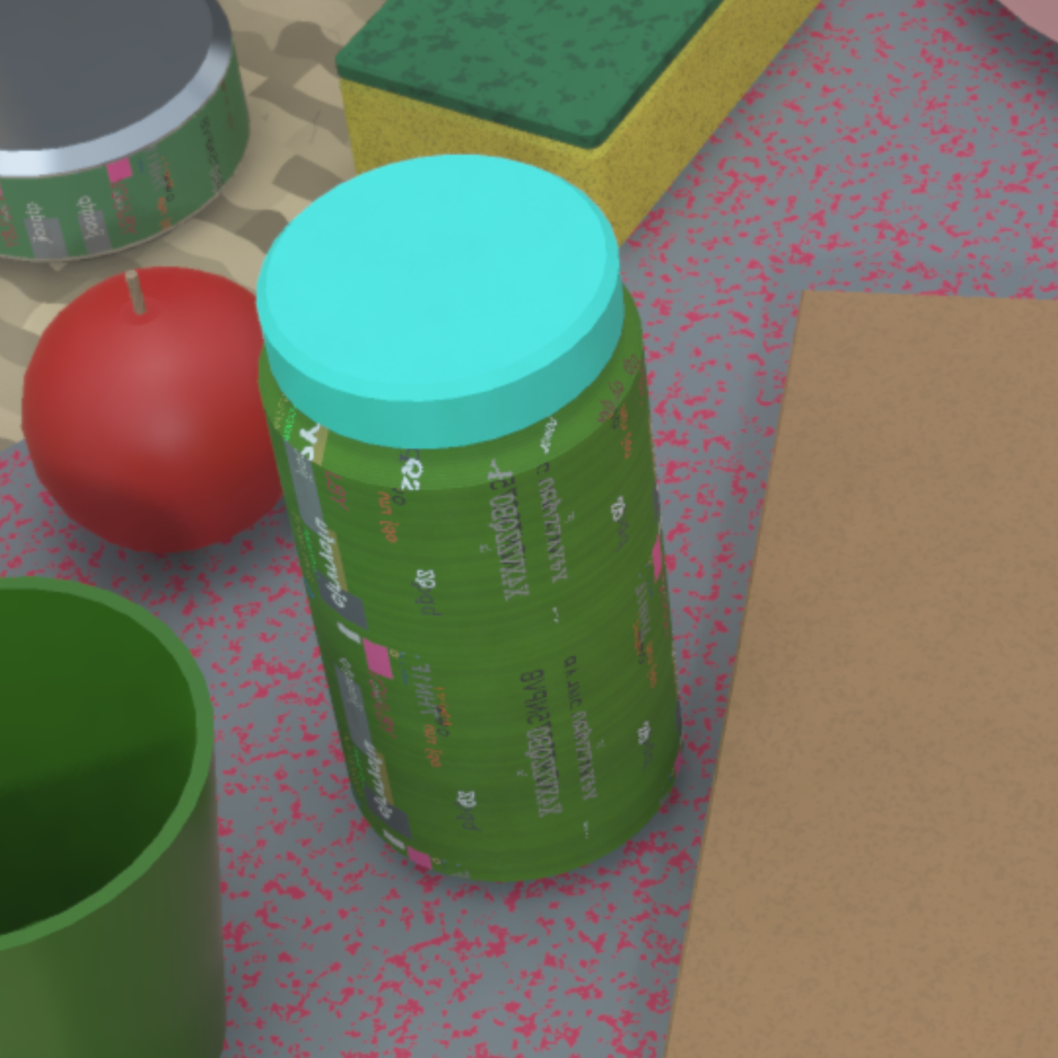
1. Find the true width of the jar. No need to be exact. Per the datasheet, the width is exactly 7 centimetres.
7 centimetres
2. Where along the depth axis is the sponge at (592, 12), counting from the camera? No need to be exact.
approximately 77 centimetres
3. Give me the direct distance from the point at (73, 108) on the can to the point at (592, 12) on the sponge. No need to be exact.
approximately 14 centimetres
